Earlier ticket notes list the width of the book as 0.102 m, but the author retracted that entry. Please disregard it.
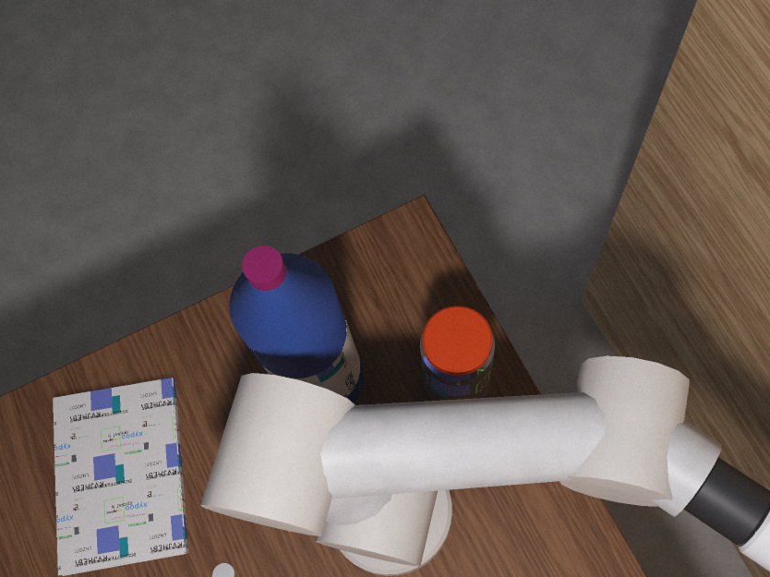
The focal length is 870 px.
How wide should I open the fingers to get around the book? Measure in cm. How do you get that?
Distance ≈ 89.1 cm
Edges: (56, 481), (182, 471)
Span in pixels = √((182 - 56)² + (481 - 471)²) = 126 px
Physical span = distance · span in pixels / focal length = 89.1 · 126 / 870 = 12.9 cm
